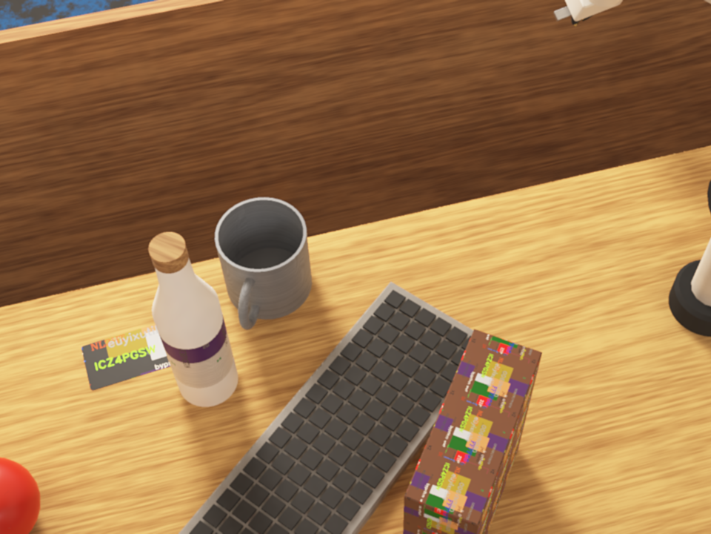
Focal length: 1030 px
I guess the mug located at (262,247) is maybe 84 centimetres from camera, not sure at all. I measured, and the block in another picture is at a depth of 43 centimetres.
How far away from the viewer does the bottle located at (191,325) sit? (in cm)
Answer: About 89.9 centimetres.
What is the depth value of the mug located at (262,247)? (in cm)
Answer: About 111.6 centimetres.
